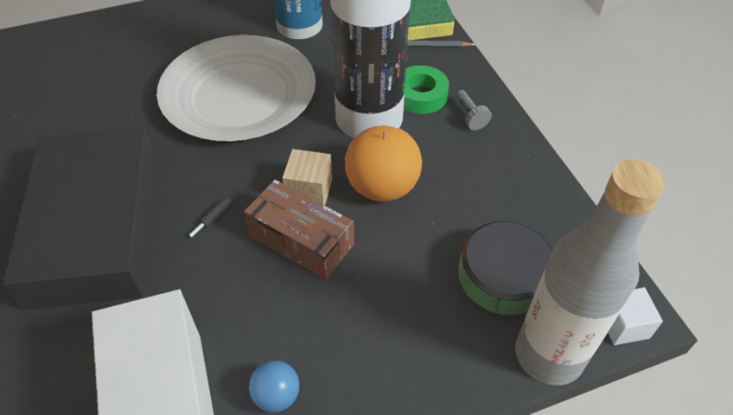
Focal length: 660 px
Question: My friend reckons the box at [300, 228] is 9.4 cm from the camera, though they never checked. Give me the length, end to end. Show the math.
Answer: Depth ~ 61.6 cm
Opposite edges: (254, 201), (346, 254)
Apparent size = sqrt((346 - 254)**2 + (254 - 201)**2) = 106 px
True size = depth * apparent size / focal length = 61.6 * 106 / 660 = 9.9 cm
